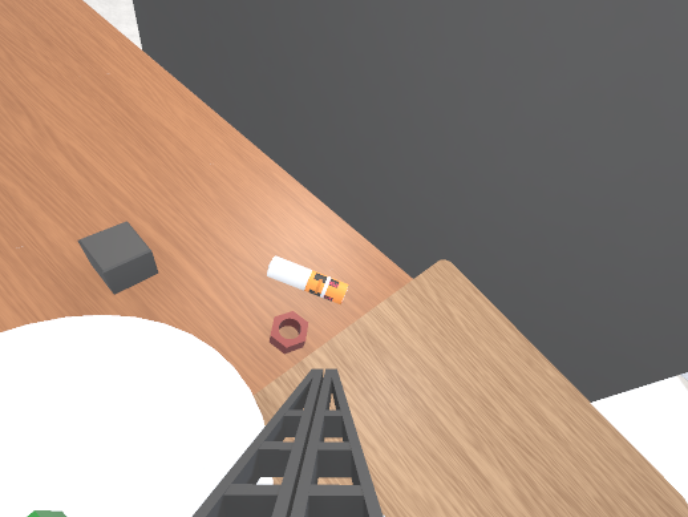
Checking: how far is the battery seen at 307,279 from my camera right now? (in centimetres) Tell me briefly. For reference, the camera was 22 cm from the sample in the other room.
Roughly 29.1 cm from the viewpoint.
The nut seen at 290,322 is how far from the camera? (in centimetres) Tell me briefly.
Estimated at 27.8 cm.
